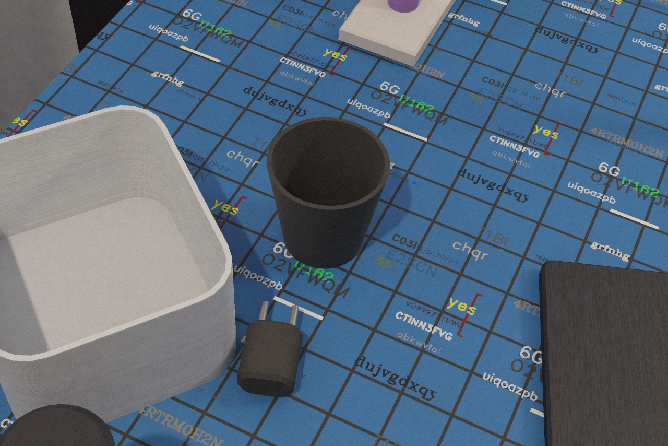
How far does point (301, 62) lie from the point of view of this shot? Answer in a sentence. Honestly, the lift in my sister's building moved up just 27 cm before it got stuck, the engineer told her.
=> Seen from the camera, point (301, 62) lies at a depth of 78 cm.
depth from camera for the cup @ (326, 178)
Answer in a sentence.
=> The depth at the cup @ (326, 178) is 67 cm.
